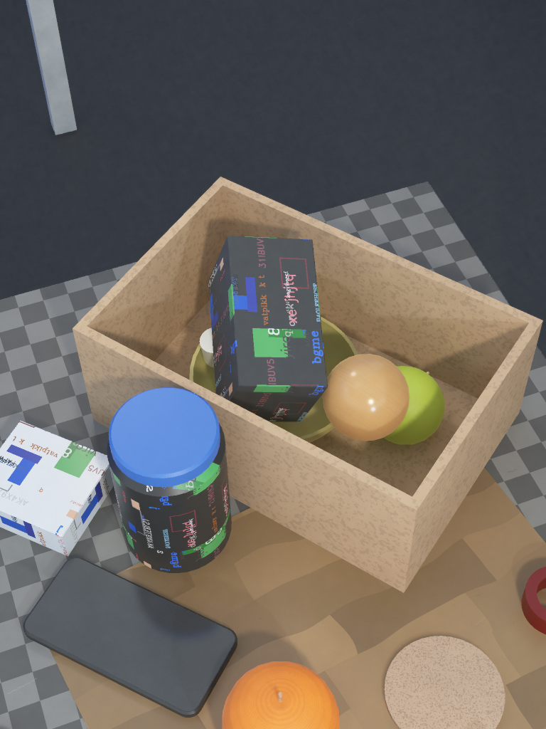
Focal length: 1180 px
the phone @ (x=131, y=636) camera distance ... 34.2 inches
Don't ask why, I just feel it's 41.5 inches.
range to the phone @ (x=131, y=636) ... 34.2 inches
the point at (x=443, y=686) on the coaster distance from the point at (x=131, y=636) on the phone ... 9 inches
